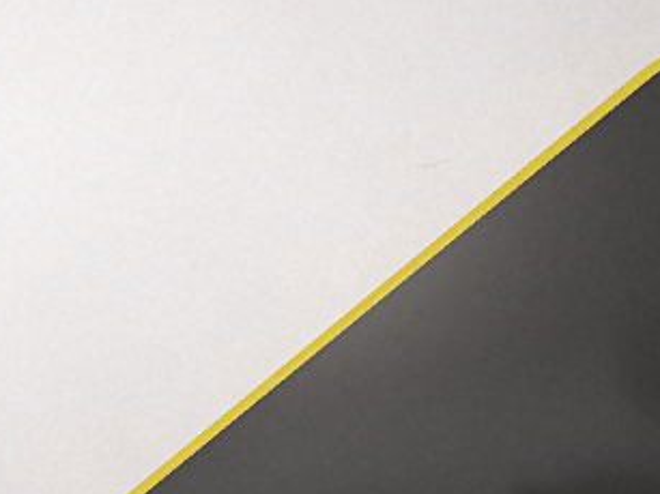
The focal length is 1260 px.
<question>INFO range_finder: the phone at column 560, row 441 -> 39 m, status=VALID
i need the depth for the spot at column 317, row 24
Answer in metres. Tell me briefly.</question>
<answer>That's 0.2 m.</answer>
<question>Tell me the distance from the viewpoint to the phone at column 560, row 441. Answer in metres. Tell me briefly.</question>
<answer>About 0.176 m, going by the photo. Is 39 m a typo?</answer>
